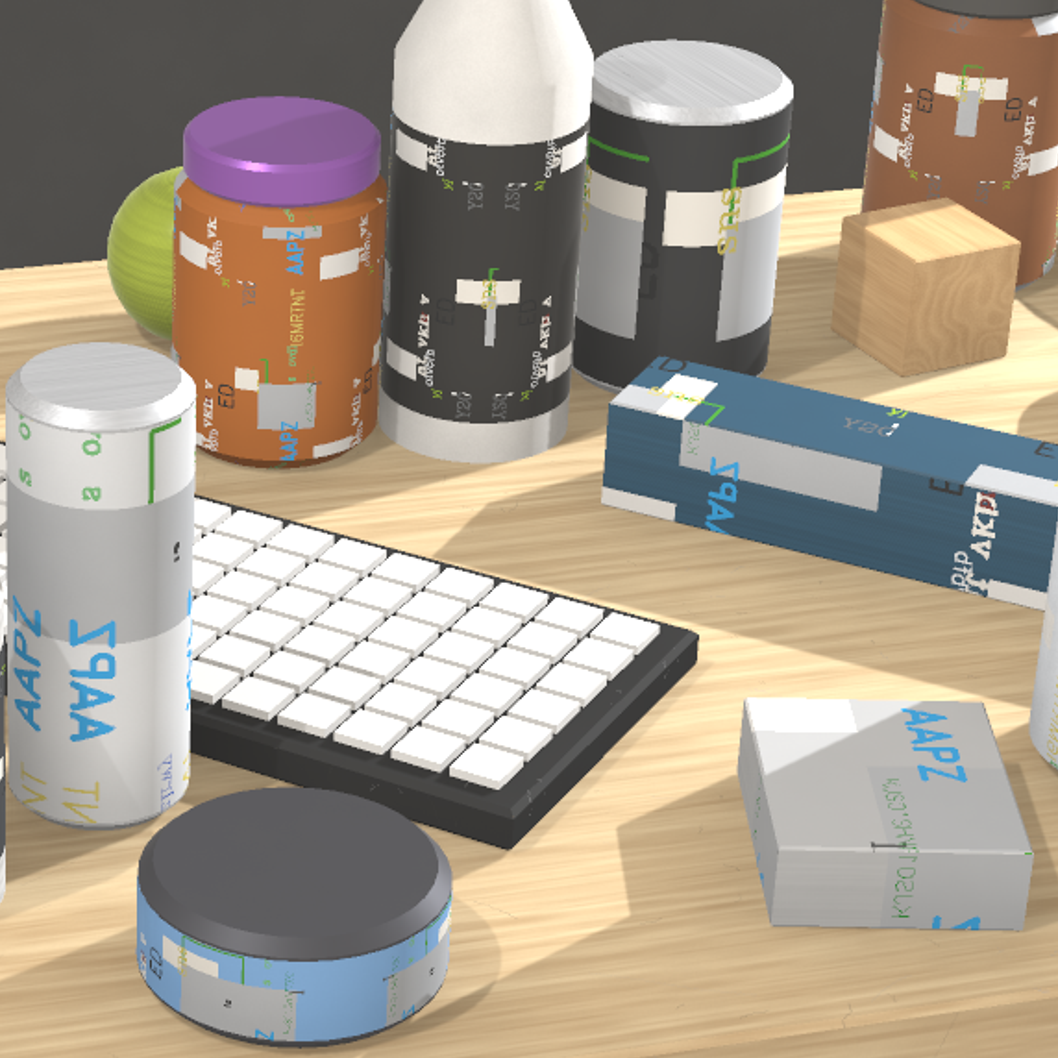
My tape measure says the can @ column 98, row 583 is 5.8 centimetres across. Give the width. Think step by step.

True span ~ 5.8 cm (from the question)
There's nothing to calculate: the width is 5.8 cm.
